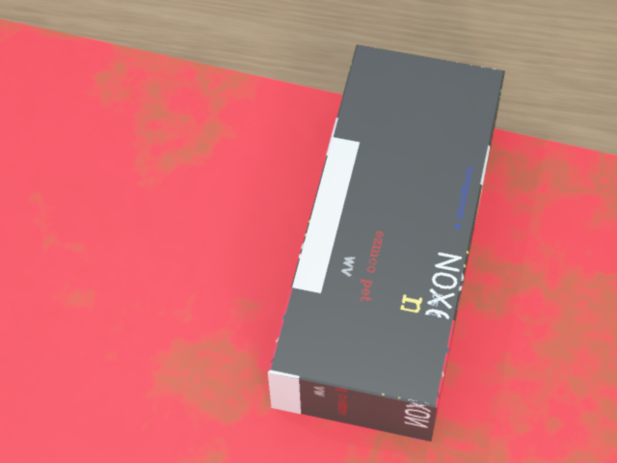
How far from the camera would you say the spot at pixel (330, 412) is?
56.4 cm
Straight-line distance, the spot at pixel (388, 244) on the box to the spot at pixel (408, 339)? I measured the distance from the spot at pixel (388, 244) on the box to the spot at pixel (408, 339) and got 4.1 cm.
4.1 cm
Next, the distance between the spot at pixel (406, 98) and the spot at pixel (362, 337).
11 cm
